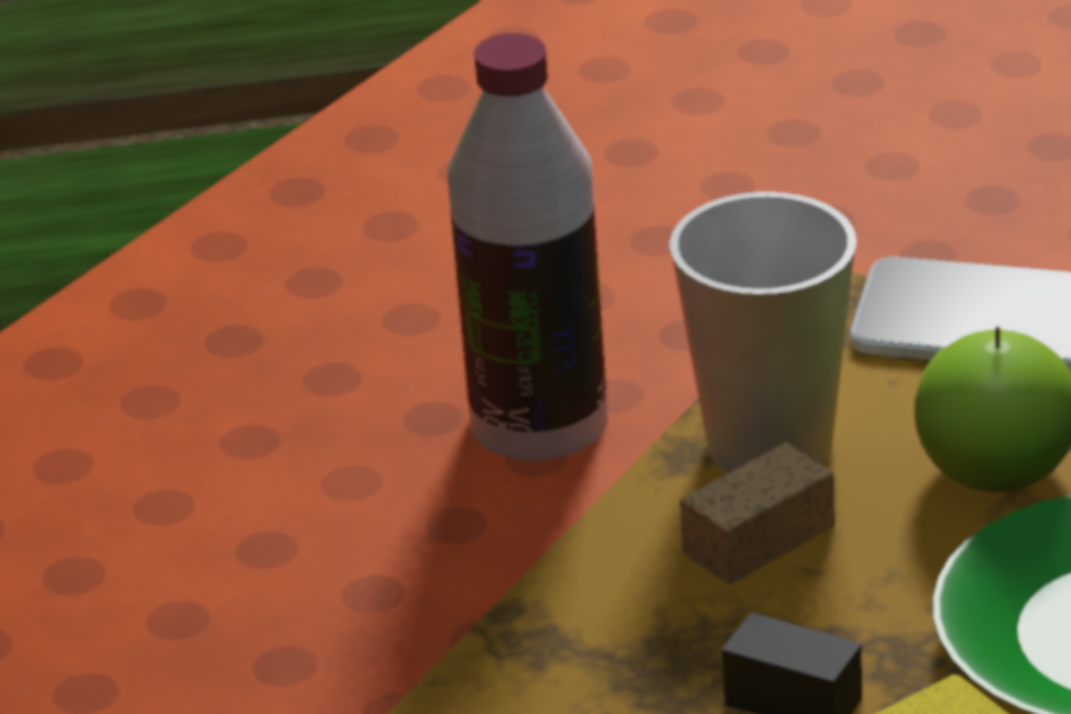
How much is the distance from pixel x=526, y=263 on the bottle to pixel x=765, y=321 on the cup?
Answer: Approx. 11 cm
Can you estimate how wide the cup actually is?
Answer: Approx. 7 cm
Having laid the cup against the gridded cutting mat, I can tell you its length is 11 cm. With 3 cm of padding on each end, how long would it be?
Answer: 17 cm
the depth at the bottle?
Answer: Approx. 174 cm
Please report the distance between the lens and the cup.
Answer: Approx. 172 cm
